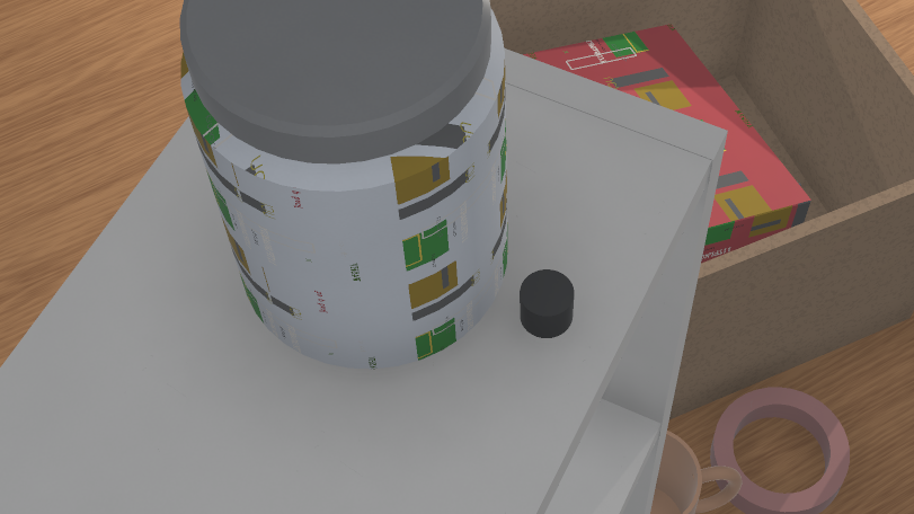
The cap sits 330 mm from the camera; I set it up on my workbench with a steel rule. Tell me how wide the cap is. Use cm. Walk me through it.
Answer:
Distance ≈ 33.0 cm (given)
Endpoints: (520, 303), (573, 303)
Size in pixels = 573 − 520 = 53 px
Focal length ≈ 1430 px
Actual size = distance × size in pixels ÷ focal length = 33.0 × 53 ÷ 1430 = 1.2 cm
